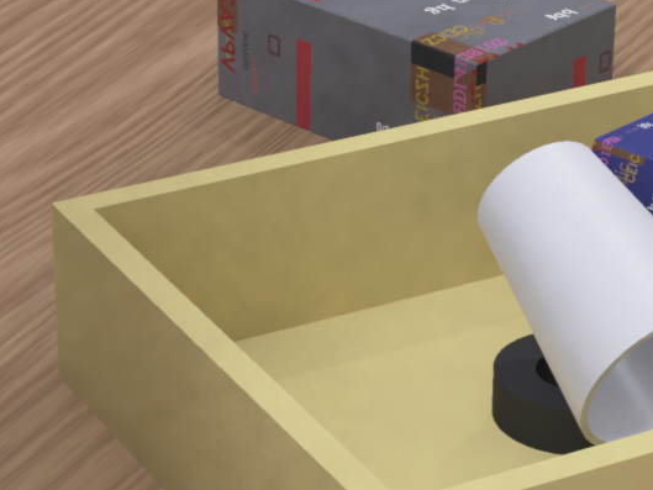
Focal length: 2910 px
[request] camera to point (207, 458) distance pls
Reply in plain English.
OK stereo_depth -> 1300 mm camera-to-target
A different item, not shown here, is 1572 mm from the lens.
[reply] Measured from the camera, point (207, 458) is 1300 mm away.
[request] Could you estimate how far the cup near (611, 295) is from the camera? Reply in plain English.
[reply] Along the camera's viewing axis, the cup near (611, 295) is 1308 mm out.
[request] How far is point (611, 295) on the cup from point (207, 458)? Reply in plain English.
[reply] The segment joining point (611, 295) on the cup and point (207, 458) has a length of 196 mm.
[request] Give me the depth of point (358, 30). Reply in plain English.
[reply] The distance from the camera to point (358, 30) is 1659 mm.
